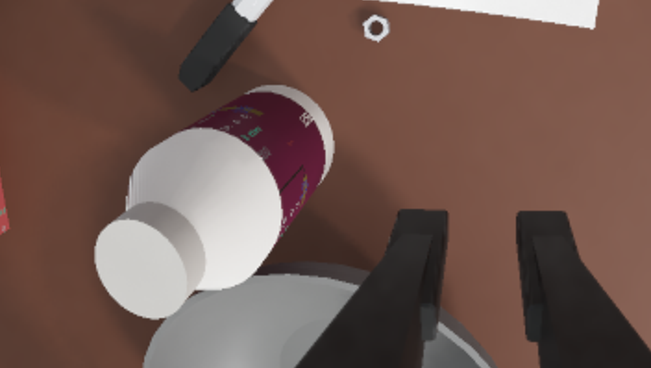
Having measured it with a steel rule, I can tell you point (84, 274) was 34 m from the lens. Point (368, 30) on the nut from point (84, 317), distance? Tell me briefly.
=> Around 23.5 cm.
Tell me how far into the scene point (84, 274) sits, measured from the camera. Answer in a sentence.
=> It looks closer to 34.1 cm, so I'd double-check that 34 m.
